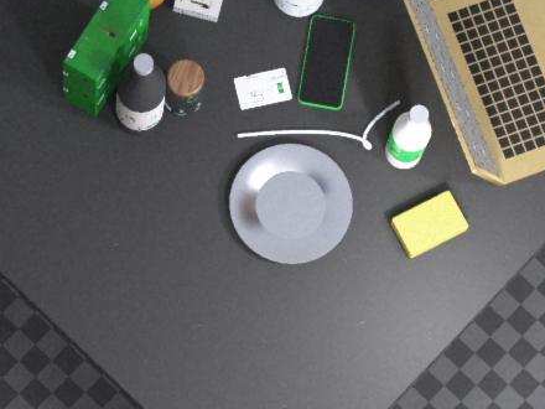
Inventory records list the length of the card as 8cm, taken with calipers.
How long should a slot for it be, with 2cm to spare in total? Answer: 10cm
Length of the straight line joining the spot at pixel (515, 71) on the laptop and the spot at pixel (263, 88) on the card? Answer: 40cm
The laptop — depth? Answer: 480cm
